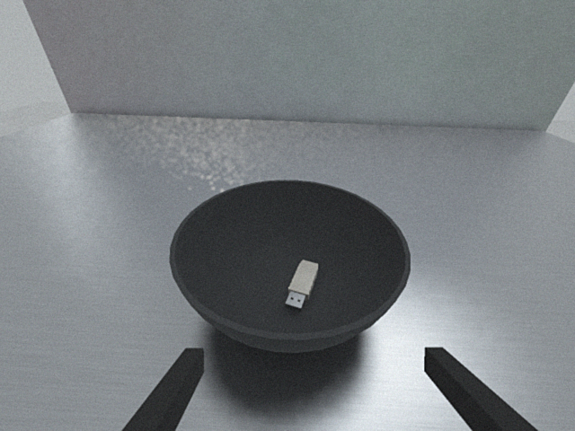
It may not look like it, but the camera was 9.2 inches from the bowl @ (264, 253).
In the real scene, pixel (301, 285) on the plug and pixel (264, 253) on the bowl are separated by 2 inches, point to point.
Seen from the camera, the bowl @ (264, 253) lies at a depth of 9.2 inches.
